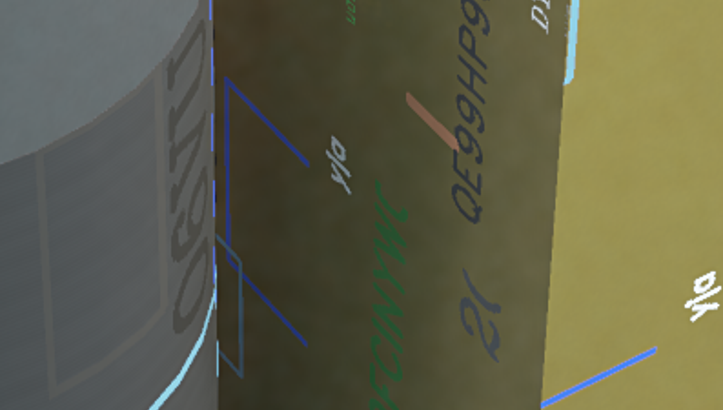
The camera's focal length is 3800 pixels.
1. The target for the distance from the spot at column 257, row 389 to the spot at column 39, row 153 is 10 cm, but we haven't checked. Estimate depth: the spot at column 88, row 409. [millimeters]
395
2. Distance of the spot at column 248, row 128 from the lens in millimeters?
467
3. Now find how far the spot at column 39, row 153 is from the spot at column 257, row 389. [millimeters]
134
